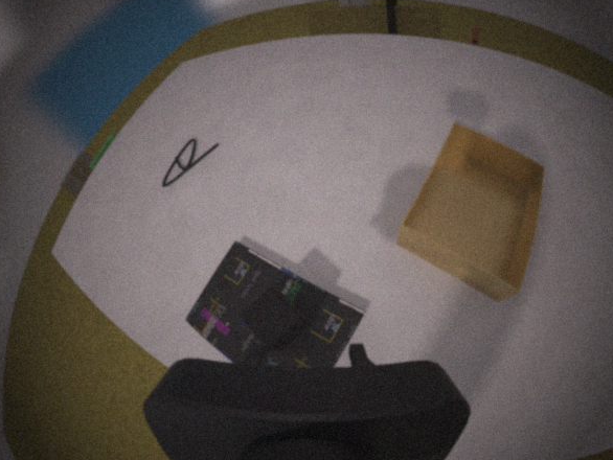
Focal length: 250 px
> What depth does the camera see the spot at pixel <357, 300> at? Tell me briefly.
The camera is separated from the spot at pixel <357, 300> by 24.6 cm.
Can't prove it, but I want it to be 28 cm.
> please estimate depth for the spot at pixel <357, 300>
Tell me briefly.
The distance from the camera to the spot at pixel <357, 300> is 24.6 cm.
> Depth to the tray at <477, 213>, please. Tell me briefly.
The z-distance from the camera to the tray at <477, 213> is 24.7 cm.
